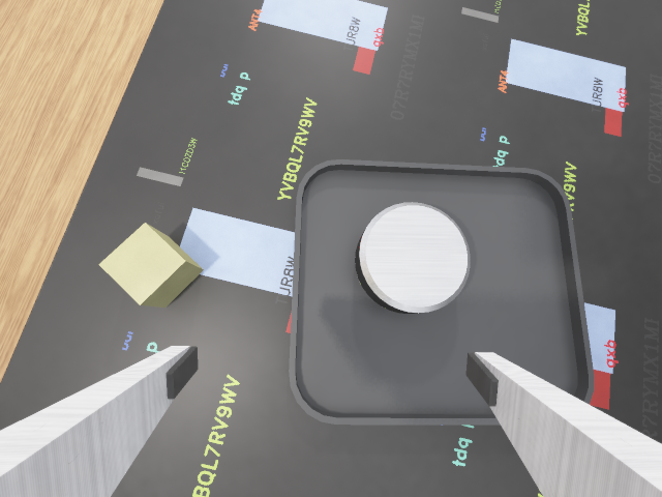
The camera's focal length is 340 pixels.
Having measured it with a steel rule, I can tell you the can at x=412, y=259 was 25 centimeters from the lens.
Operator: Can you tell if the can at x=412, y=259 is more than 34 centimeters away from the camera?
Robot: no
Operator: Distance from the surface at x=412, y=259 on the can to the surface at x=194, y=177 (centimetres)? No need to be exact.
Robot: around 20 centimeters
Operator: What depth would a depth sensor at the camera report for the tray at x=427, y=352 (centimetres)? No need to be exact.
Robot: around 27 centimeters
